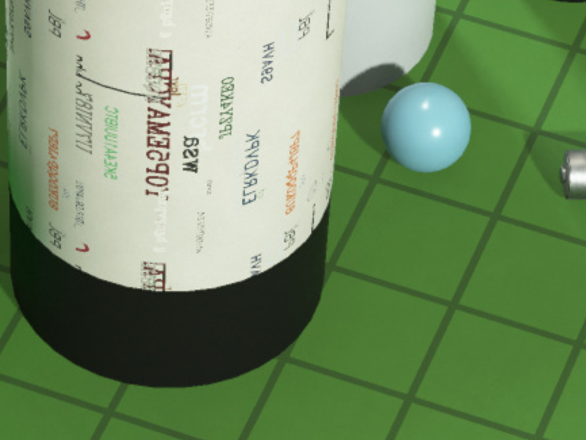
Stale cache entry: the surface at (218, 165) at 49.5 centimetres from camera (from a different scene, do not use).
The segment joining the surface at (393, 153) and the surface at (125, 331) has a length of 10.9 centimetres.
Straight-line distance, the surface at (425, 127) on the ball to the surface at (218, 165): 11.8 centimetres.
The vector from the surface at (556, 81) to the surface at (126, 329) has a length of 17.4 centimetres.
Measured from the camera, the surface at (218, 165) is 93.4 centimetres away.
